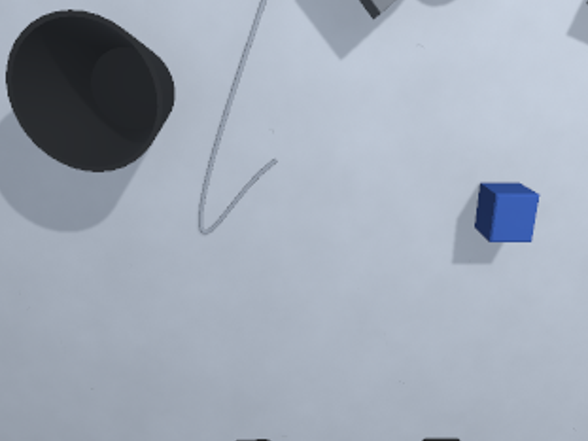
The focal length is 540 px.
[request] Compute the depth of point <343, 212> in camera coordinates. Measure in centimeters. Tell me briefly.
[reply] Around 43 cm.
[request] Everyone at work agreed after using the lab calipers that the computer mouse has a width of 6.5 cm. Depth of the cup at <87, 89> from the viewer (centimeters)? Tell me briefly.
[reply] Close to 40 cm.
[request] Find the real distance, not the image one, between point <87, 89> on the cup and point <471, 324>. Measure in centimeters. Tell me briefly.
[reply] About 34 cm.
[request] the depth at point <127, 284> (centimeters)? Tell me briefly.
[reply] 45 cm from the camera.
